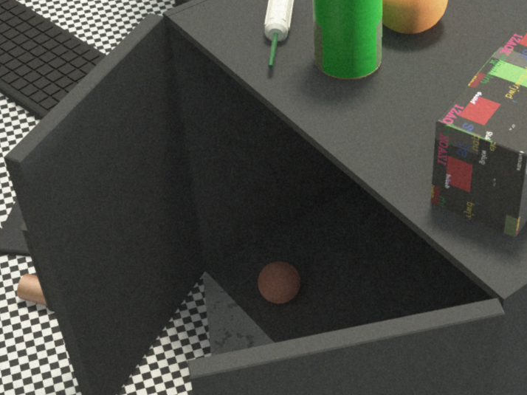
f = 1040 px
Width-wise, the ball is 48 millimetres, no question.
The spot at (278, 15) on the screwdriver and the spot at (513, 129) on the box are 317 millimetres apart.
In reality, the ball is 48 millimetres wide.
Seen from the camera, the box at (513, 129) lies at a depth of 786 millimetres.
